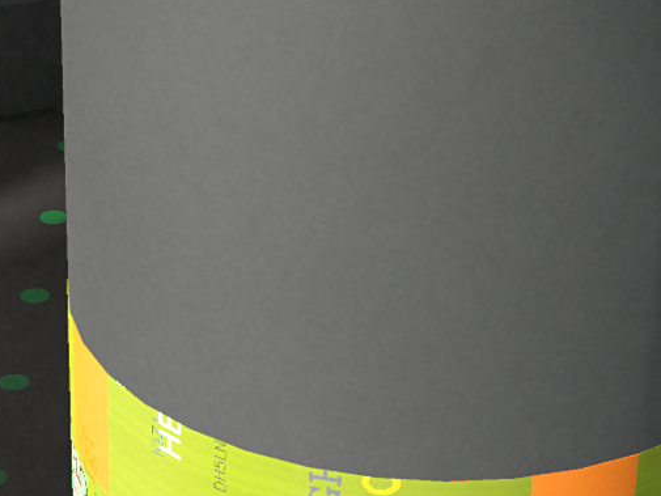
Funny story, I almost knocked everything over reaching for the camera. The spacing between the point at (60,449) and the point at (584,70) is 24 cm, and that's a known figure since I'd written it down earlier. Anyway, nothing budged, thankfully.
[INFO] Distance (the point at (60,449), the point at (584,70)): 24 cm.
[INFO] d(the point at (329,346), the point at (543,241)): 2 cm.
